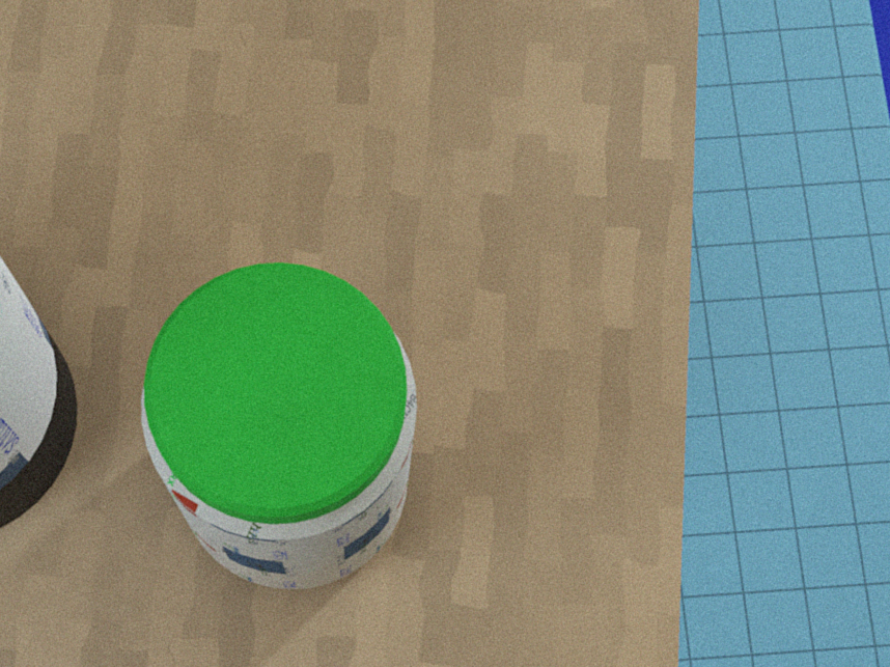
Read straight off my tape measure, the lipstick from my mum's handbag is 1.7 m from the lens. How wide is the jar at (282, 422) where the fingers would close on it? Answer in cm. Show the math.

Depth ≈ 44.2 cm
Opposite edges: (141, 407), (412, 441)
Apparent span = √((412 - 141)² + (441 - 407)²) = 273 px
Focal length ≈ 1600 px
Actual span = depth · apparent span / focal length = 44.2 · 273 / 1600 = 7.5 cm
